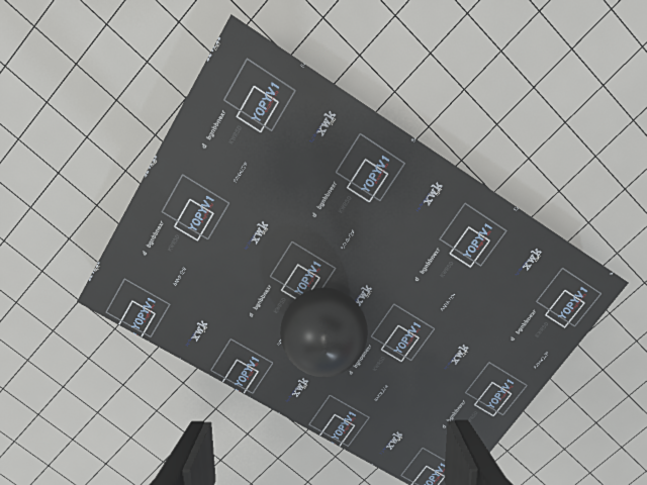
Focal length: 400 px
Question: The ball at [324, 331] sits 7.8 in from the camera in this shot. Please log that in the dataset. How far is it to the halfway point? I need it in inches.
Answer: 3.9 in.

